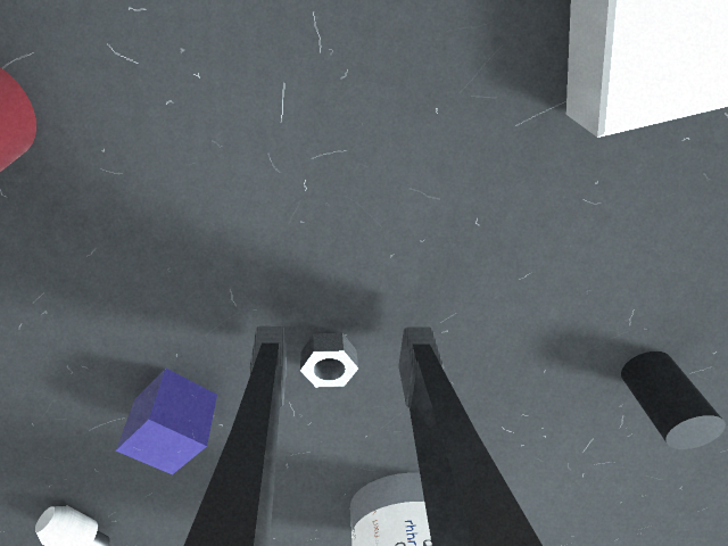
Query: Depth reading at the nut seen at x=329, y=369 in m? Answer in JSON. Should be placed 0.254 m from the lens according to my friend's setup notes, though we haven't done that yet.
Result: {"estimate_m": 0.192}
